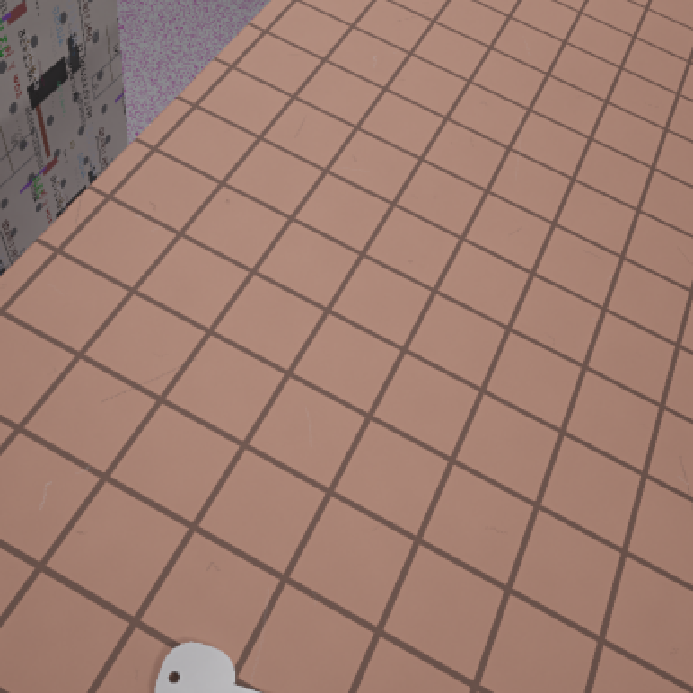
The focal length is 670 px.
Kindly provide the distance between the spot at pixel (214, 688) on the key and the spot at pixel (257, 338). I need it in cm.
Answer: 14.9
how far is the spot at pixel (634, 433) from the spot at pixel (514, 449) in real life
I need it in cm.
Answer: 6.3
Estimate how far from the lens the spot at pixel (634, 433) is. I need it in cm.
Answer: 32.4
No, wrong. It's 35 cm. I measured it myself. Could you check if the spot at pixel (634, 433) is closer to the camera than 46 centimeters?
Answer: Yes.
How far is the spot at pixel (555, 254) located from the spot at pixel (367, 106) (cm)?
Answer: 14.9
